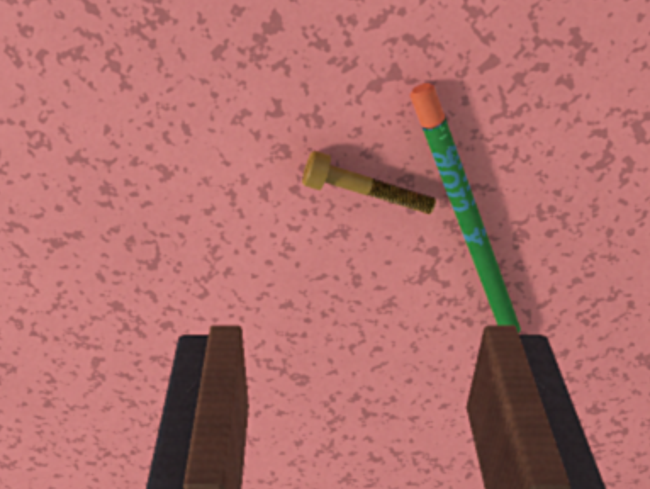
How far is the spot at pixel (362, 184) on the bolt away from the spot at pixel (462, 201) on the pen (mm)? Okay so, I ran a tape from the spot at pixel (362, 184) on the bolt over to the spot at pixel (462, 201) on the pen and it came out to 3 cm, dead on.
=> That's given as 30 mm.
